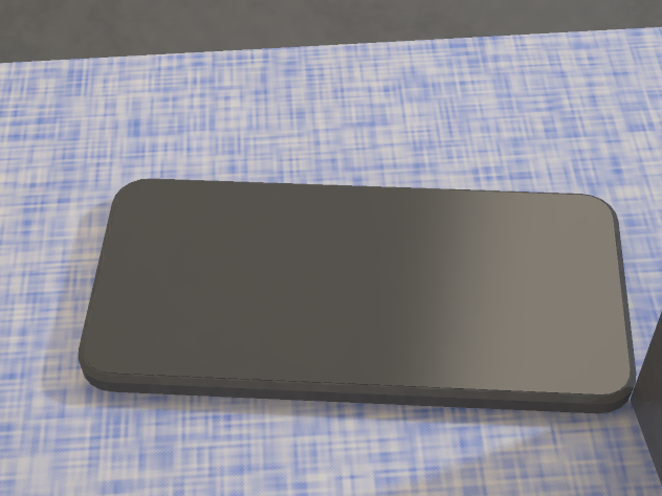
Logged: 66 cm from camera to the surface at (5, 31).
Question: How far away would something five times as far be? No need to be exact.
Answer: Going by the figure you gave, it's 330 cm.

